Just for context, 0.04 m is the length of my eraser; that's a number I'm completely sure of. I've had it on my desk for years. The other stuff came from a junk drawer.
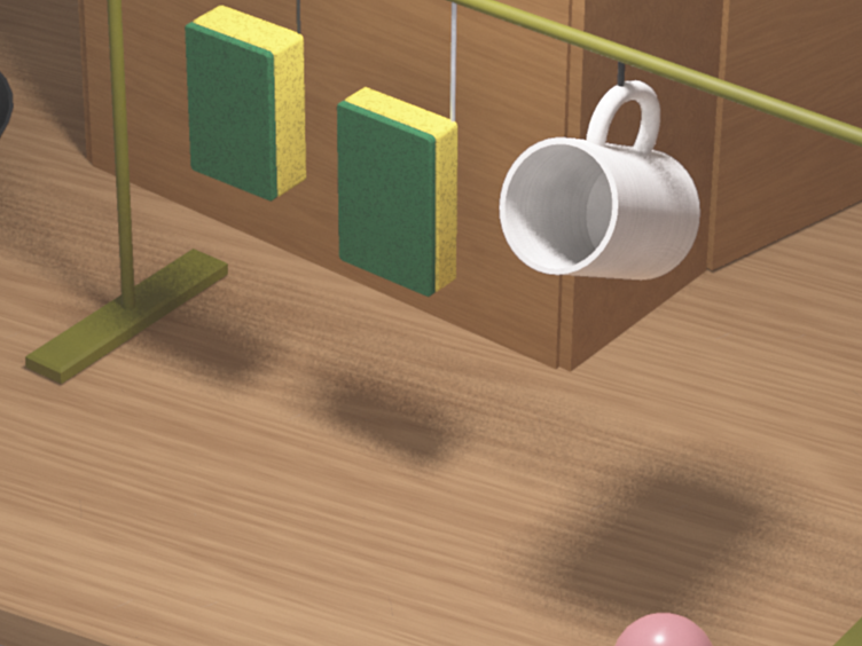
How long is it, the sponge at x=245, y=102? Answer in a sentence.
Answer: The span of the sponge at x=245, y=102 along its longest direction is 0.1 m.
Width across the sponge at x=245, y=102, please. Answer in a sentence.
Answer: The sponge at x=245, y=102 measures 0.07 m across.
